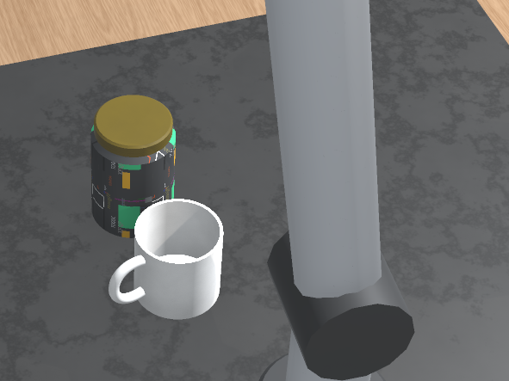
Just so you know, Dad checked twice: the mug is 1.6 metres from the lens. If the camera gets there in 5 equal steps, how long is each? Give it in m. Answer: 0.32 metres
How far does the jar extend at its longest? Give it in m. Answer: 0.14 metres
